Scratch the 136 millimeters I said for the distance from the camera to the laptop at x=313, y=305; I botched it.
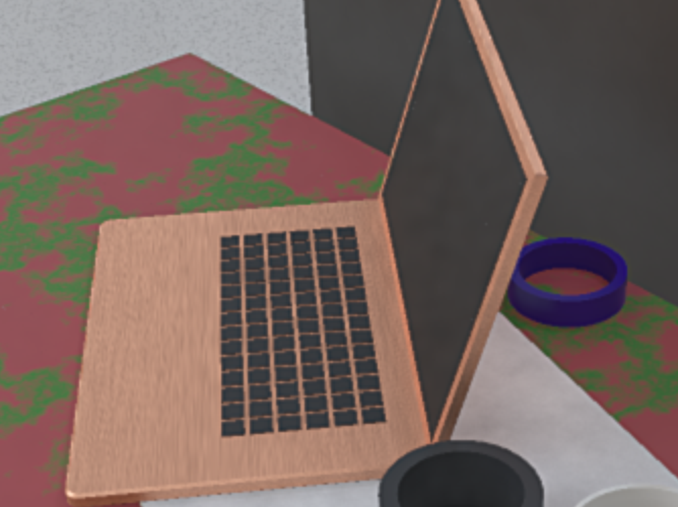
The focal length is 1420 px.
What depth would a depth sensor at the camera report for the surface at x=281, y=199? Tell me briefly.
Relative to the camera, the surface at x=281, y=199 sits at a depth of 1253 millimeters.
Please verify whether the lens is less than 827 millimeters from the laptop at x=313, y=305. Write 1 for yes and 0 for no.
0
